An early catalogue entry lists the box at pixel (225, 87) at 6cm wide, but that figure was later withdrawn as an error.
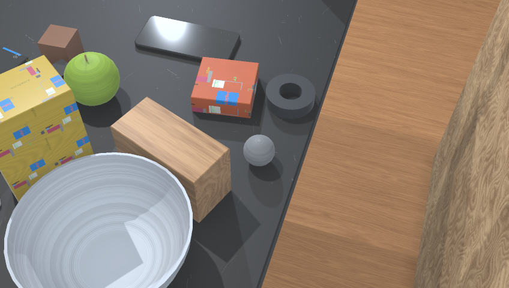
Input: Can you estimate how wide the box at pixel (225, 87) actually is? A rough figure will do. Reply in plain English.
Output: In reality, the box at pixel (225, 87) is 8cm wide.
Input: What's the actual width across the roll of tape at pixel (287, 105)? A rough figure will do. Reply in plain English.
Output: The roll of tape at pixel (287, 105) has a width of 7cm.
